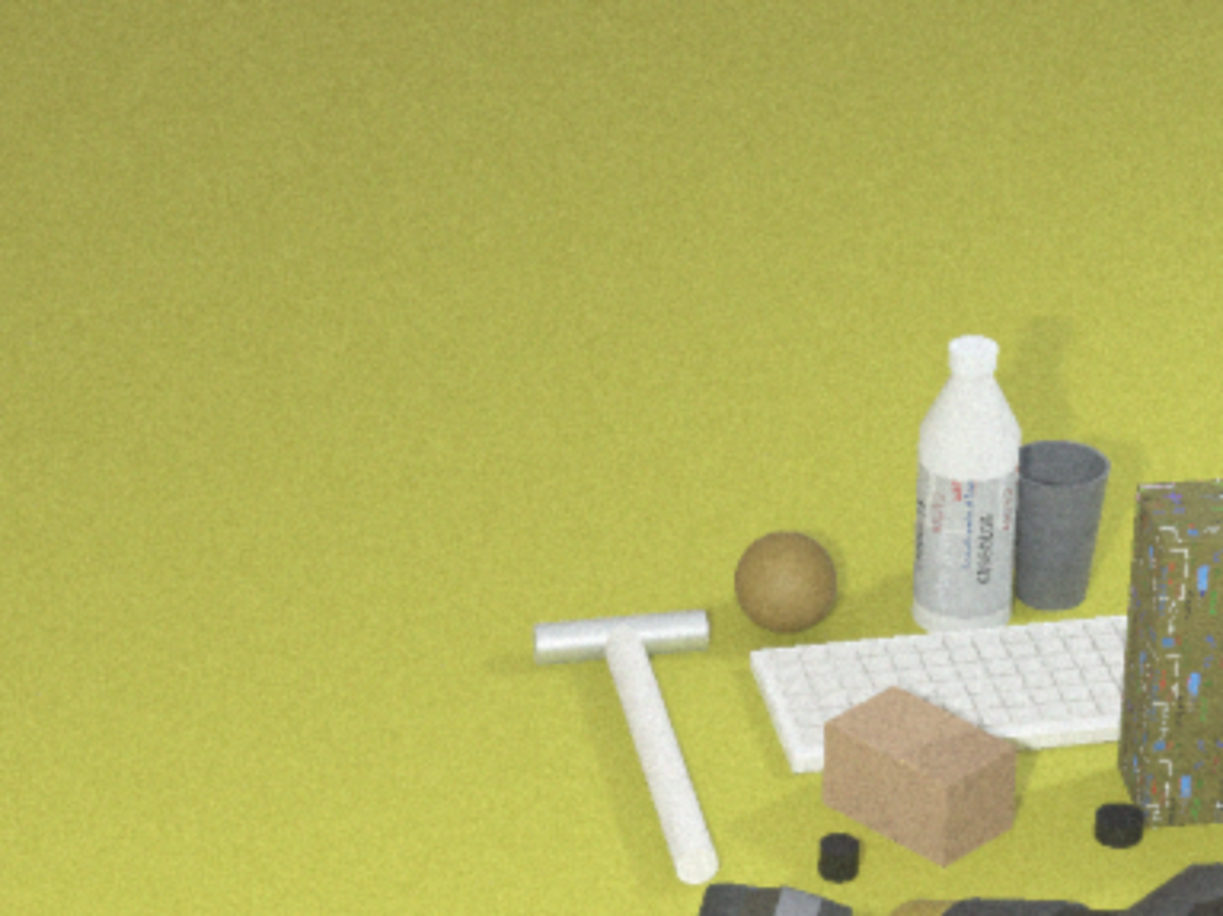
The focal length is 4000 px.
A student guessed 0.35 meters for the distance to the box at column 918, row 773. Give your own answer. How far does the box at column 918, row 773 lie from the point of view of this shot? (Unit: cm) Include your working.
Physical size ≈ 12.4 cm
Edges: (825, 729), (1011, 822)
Size in the image = √((1011 − 825)² + (822 − 729)²) = 208 px
Depth = focal length × physical size / size in the image = 4000 × 12.4 / 208 = 238.5 cm
